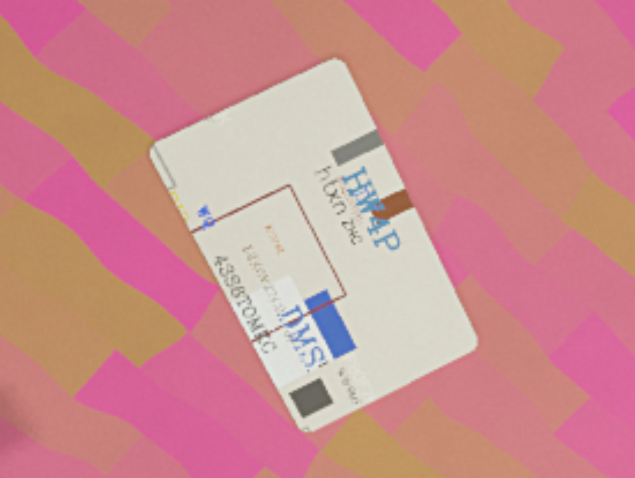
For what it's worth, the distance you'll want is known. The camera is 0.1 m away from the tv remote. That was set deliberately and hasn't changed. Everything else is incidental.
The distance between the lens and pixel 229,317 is 0.265 m.
